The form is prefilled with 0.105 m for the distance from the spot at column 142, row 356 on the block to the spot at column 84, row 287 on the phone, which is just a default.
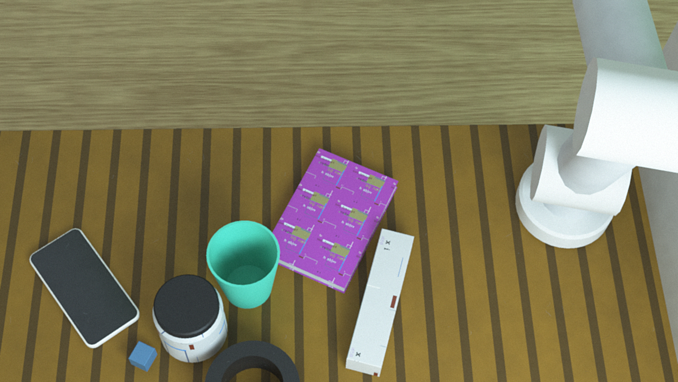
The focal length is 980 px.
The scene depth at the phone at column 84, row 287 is 1.276 m.
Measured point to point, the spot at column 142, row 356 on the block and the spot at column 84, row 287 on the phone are 0.132 m apart.
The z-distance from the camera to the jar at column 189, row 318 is 1.165 m.
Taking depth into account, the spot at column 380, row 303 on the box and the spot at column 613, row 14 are 0.457 m apart.
